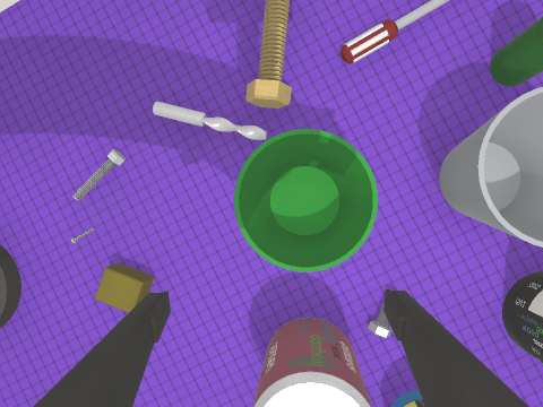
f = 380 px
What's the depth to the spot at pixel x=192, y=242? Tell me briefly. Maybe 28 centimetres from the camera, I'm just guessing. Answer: Depth: 32.8 centimetres.
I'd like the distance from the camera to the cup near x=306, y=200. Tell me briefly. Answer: Estimated at 31.6 centimetres.
